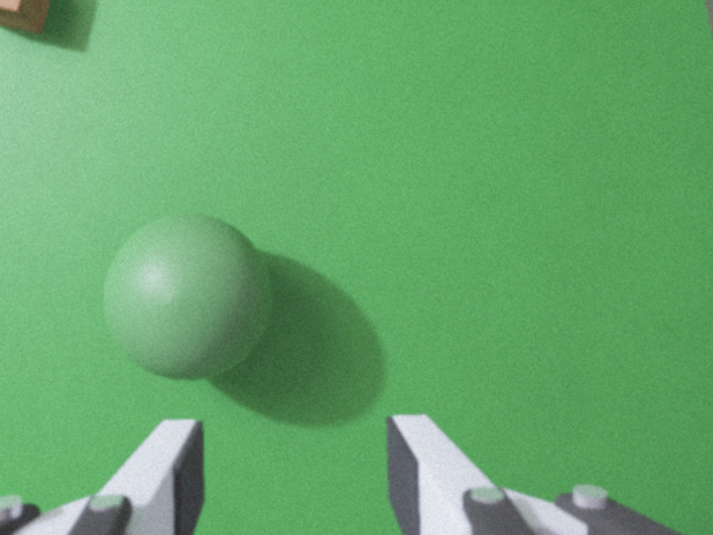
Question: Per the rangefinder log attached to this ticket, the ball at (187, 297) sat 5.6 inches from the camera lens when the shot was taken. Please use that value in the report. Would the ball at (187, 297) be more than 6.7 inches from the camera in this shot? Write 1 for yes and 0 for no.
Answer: 0

